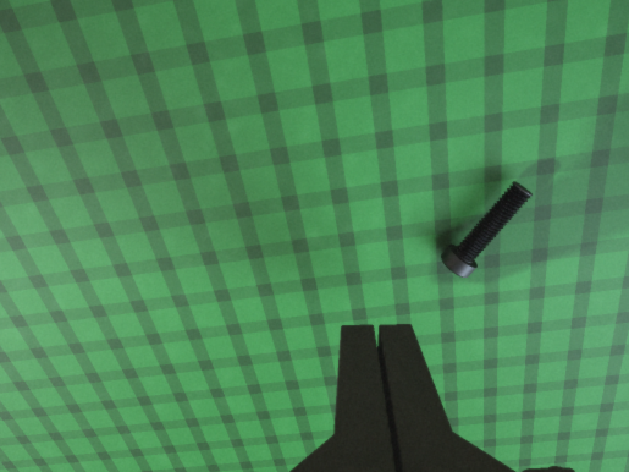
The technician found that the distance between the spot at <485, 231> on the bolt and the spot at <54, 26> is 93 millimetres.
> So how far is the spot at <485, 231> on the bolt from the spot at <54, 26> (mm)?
93 millimetres
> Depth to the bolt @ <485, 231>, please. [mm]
About 94 millimetres
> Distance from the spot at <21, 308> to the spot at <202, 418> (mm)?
About 58 millimetres
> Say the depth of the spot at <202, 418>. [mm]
About 135 millimetres
